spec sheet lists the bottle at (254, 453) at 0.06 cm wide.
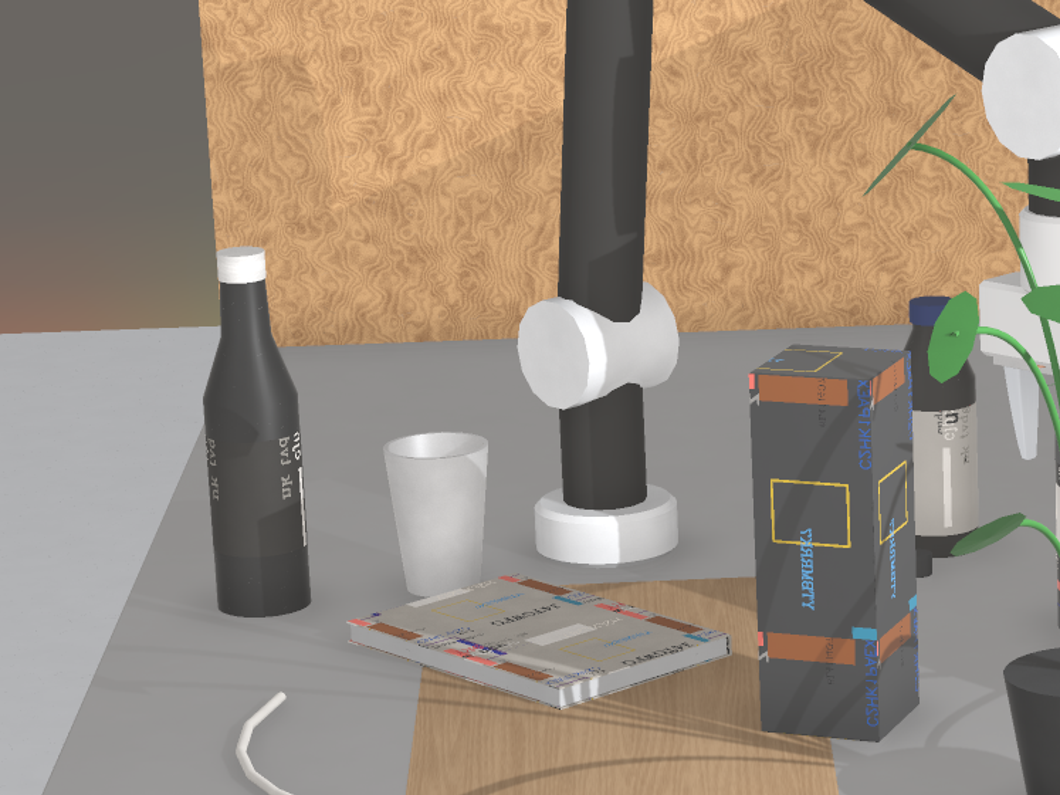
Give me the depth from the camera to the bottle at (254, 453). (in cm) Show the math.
0.06 cm can't be right, so I'll go by the picture.
Actual span ≈ 5.9 cm
Edge pixels: (206, 435), (300, 428)
Apparent span = √((300 − 206)² + (435 − 428)²) = 94 px
Focal length ≈ 4280 px
Distance = focal length × actual span ÷ apparent span = 4280 × 5.9 ÷ 94 = 268.6 cm
